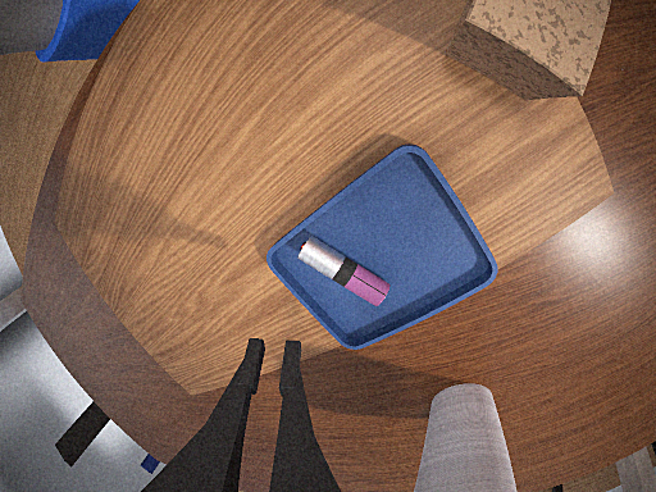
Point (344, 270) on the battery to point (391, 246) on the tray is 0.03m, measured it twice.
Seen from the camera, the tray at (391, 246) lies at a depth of 0.16m.
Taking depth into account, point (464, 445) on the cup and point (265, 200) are 0.205m apart.
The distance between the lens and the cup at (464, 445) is 0.143m.
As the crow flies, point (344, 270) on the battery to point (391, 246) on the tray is 0.03m.
